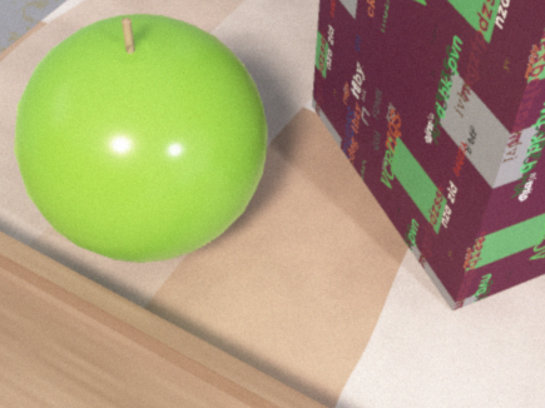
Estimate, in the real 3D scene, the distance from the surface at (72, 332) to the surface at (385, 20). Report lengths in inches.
approx 5 inches

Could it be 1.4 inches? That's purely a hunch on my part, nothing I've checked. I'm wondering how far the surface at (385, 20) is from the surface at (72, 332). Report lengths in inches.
That's roughly 5 inches.

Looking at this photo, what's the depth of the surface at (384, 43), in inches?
9.5 inches from the camera.

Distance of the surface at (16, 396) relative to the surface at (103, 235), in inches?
Roughly 2 inches in a straight line.

